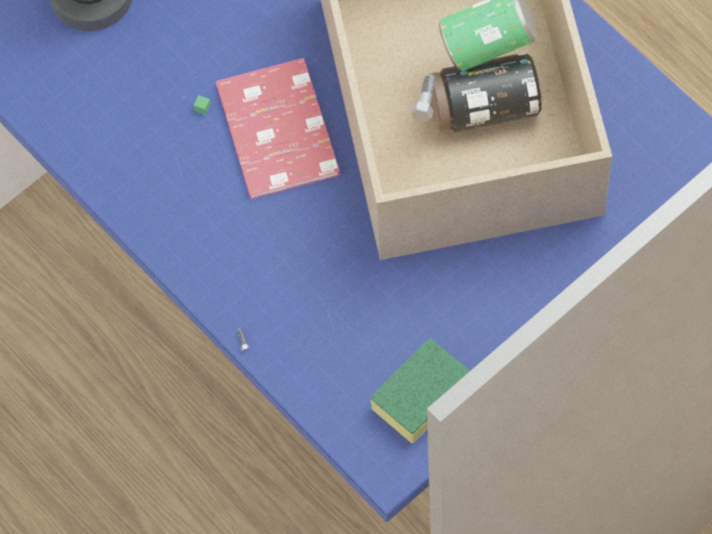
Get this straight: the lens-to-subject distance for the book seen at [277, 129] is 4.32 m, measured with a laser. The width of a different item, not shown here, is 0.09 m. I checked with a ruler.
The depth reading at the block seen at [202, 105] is 4.34 m.
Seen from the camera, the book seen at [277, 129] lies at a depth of 4.32 m.
